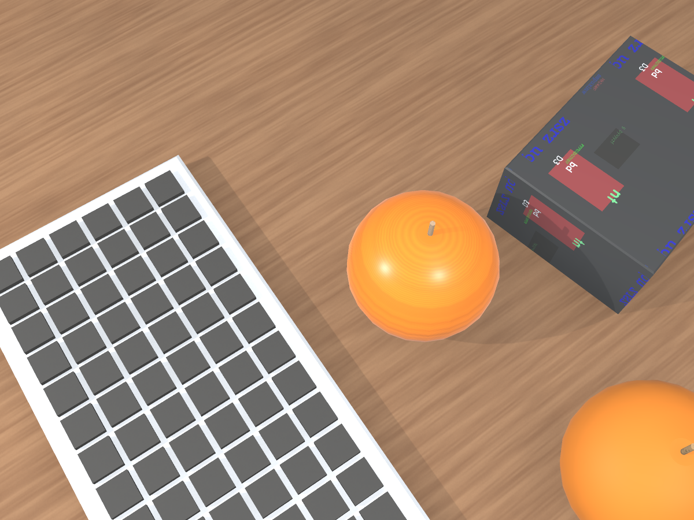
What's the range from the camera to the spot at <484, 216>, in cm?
44 centimeters
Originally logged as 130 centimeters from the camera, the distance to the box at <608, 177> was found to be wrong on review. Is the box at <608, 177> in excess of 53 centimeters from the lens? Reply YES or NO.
NO
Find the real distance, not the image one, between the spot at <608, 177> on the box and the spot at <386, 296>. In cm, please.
13 centimeters
